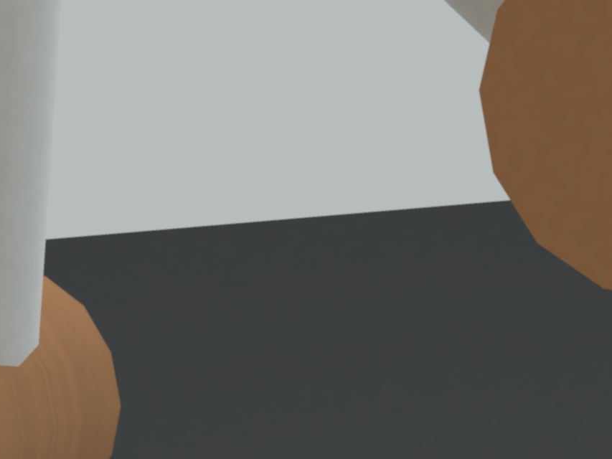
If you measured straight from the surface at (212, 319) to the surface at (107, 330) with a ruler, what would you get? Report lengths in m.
0.216
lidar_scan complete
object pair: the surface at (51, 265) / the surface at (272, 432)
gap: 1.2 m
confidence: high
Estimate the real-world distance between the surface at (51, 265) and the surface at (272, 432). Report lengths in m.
1.2
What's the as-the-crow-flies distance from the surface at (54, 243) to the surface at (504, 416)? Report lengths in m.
1.458
